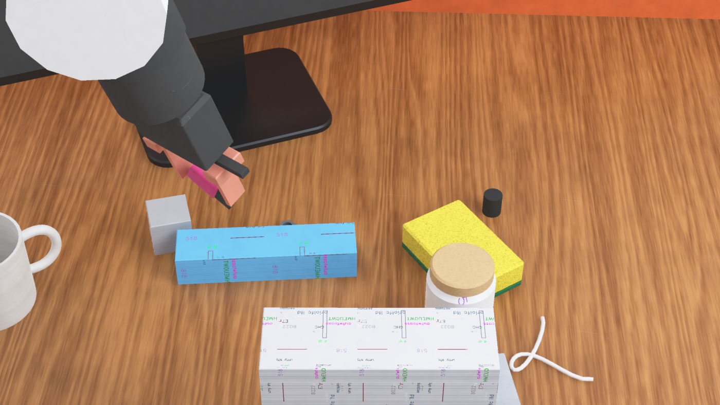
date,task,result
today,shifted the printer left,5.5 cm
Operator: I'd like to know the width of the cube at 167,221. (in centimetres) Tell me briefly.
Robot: Roughly 4.2 cm.
